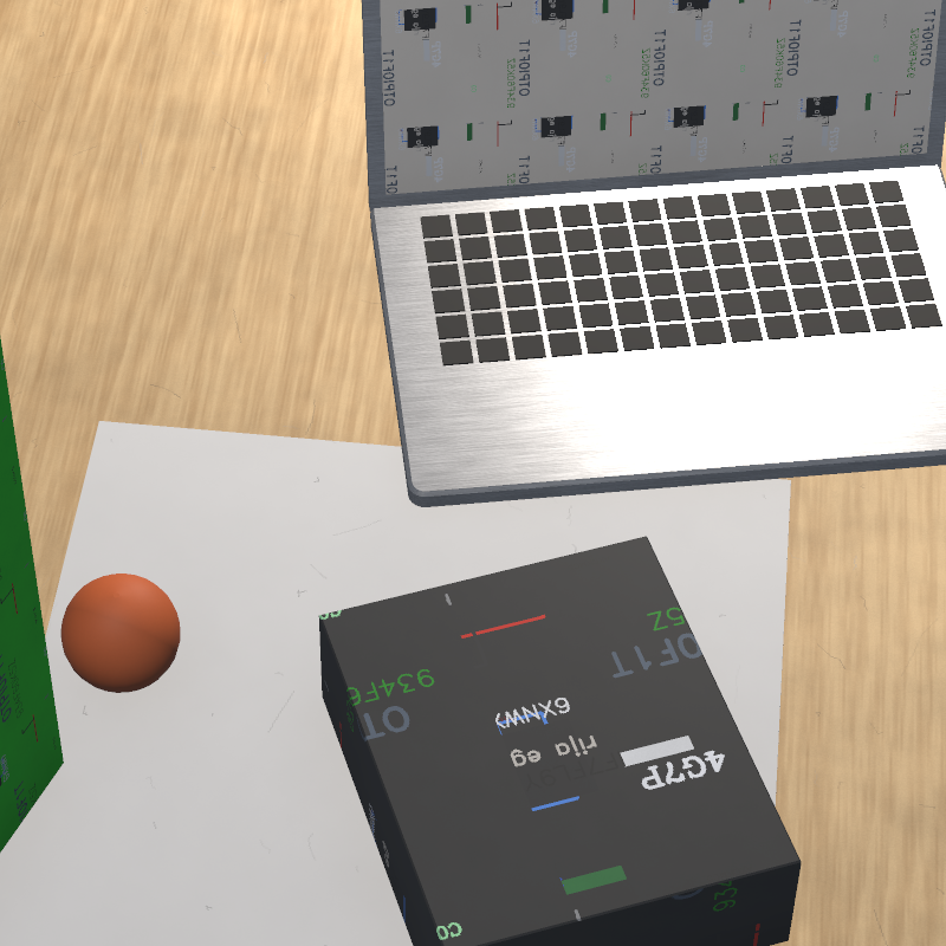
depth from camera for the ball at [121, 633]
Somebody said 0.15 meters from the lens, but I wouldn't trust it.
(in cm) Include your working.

Real size ~ 5.5 cm
Opposite edges: (78, 674), (162, 591)
Apparent size = sqrt((162 - 78)**2 + (674 - 591)**2) = 118 px
Focal length ~ 3070 px
Distance from the camera = focal length * real size / apparent size = 3070 * 5.5 / 118 = 143.1 cm
